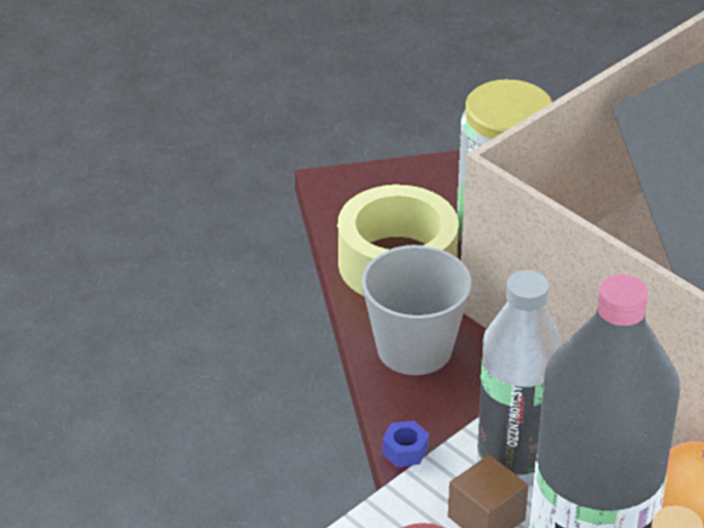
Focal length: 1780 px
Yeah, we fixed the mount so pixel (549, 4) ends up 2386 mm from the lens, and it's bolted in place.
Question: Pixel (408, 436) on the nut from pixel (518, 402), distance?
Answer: Roughly 93 mm.

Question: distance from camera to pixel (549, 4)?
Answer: 2386 mm.

